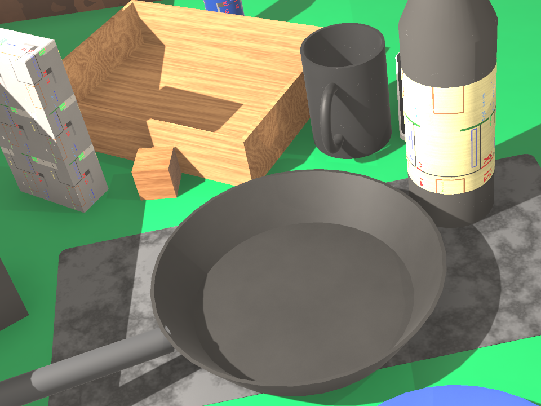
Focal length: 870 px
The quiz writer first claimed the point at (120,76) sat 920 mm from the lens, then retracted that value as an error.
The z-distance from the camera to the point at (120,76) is 1045 mm.
